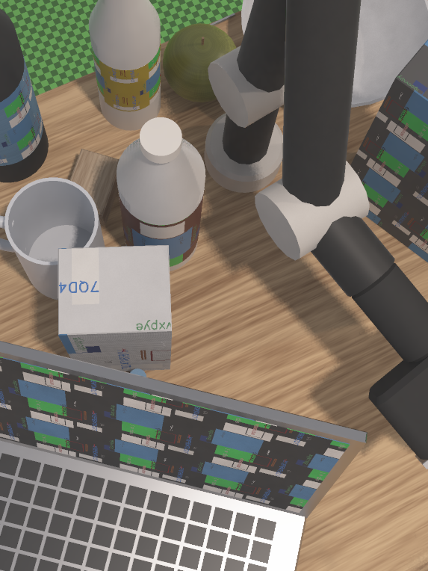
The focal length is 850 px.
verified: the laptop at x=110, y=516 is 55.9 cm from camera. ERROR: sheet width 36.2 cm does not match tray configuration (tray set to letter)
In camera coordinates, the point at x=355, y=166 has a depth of 58.7 cm.
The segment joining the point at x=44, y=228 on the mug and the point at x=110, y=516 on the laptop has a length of 20.7 cm.
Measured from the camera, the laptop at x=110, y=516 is 55.9 cm away.
